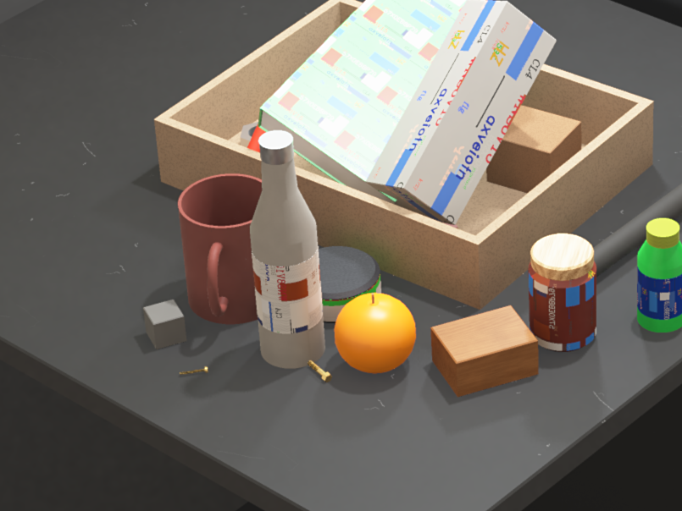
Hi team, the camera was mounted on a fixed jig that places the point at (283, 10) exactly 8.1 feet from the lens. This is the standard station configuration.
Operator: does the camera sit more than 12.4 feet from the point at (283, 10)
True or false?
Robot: false
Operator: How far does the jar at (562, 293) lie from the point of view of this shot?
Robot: 6.5 feet
